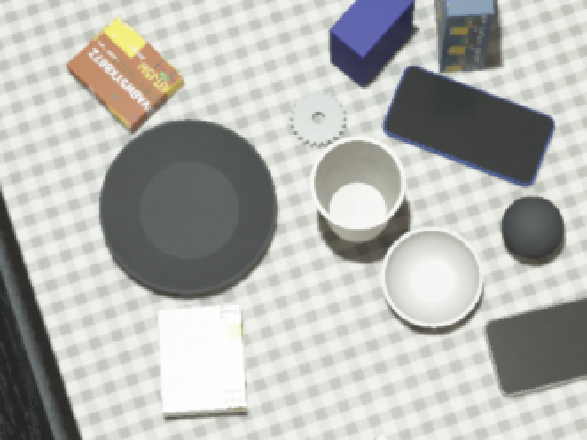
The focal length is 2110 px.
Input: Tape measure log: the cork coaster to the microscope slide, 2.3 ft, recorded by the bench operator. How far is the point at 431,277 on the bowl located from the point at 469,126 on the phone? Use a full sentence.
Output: In the real scene, the point at 431,277 on the bowl and the point at 469,126 on the phone are separated by 0.5 ft, point to point.
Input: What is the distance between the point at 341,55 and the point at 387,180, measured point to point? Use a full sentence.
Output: Between the point at 341,55 and the point at 387,180, the distance is 0.4 ft.
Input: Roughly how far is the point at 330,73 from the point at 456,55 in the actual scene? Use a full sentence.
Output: As the crow flies, the point at 330,73 to the point at 456,55 is 0.4 ft.
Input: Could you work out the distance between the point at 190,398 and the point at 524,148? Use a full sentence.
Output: A straight line from the point at 190,398 to the point at 524,148 would be 1.2 ft long.
